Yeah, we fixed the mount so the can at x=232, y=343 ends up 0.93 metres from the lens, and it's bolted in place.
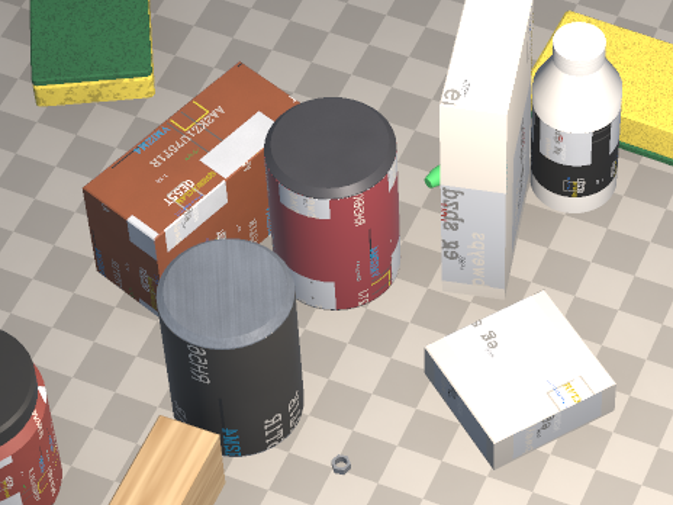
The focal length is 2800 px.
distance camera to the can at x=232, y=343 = 0.93 metres.
